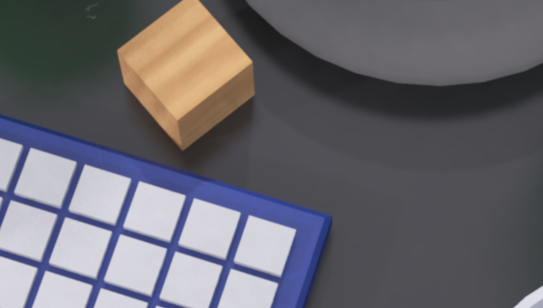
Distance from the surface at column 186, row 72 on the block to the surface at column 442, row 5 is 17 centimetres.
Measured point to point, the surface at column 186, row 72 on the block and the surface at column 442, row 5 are 17 centimetres apart.
